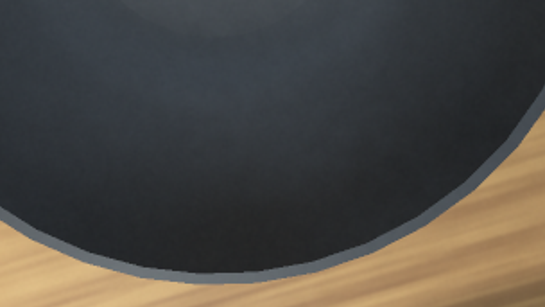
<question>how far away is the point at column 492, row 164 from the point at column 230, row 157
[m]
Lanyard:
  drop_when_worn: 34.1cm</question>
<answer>0.063 meters</answer>
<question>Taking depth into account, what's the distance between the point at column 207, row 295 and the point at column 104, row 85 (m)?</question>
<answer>0.075 meters</answer>
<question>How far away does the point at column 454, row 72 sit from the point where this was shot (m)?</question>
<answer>0.224 meters</answer>
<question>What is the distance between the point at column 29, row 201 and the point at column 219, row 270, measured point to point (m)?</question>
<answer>0.046 meters</answer>
